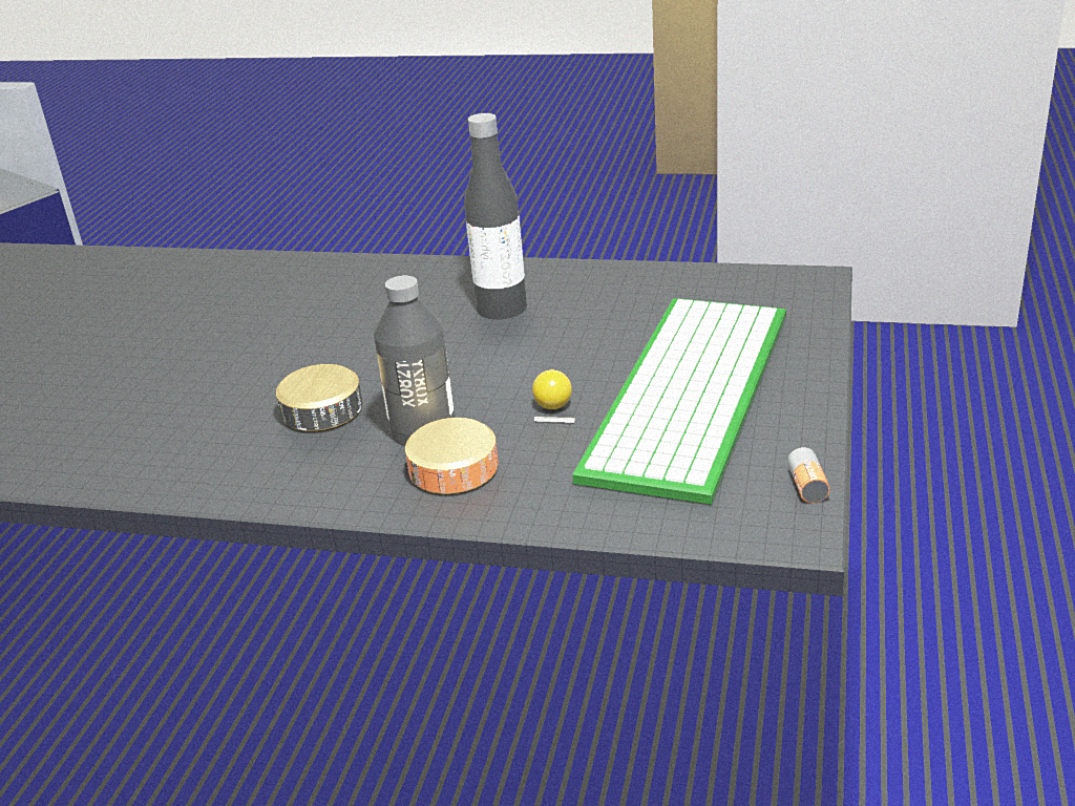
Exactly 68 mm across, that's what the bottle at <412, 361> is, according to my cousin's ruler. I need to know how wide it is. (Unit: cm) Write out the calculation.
True size = 6.8 cm (your figure)
So the width is 6.8 cm.
